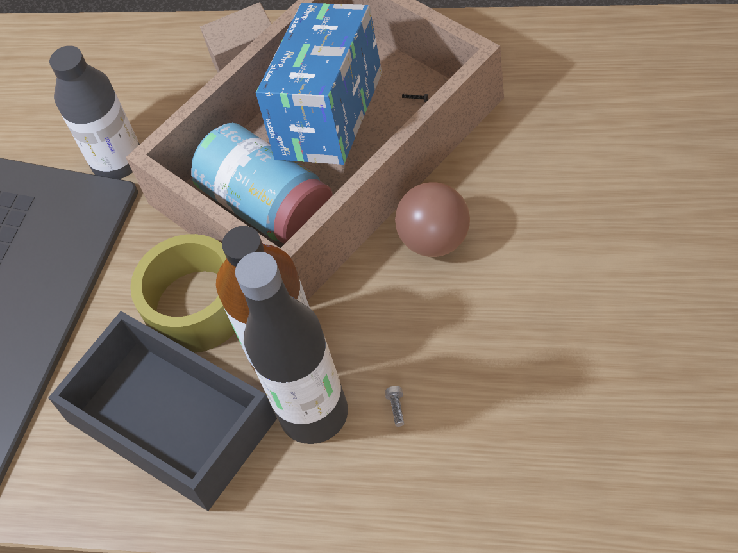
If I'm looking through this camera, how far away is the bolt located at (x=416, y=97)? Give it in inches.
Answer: about 48.9 in
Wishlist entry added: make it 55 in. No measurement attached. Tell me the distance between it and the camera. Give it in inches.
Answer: about 48.9 in
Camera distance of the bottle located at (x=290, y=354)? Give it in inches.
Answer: about 37.2 in
